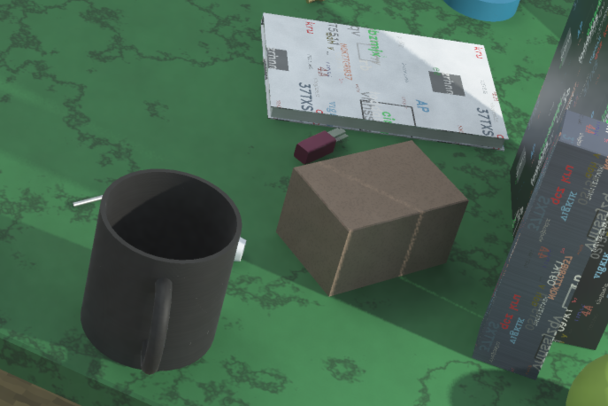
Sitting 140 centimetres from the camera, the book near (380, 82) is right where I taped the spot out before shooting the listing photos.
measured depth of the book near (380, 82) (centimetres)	140
